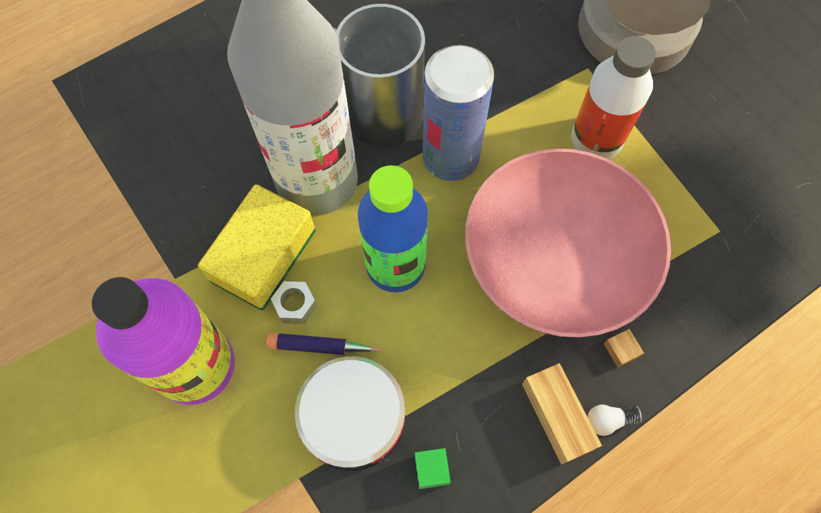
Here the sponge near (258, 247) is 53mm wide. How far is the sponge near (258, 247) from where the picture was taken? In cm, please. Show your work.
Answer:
Physical size = 5.3 cm (given)
Edge pixels: (225, 224), (291, 267)
Apparent size = √((291 − 225)² + (267 − 224)²) = 79 px
Focal length ≈ 720 px
Distance = focal length × physical size ÷ apparent size = 720 × 5.3 ÷ 79 = 48.3 cm
